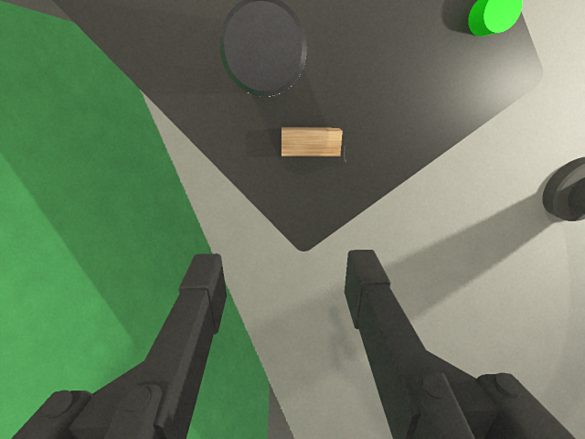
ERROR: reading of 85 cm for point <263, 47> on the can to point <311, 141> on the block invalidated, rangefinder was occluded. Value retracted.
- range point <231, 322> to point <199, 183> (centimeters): 118.5
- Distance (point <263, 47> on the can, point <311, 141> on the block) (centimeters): 13.9
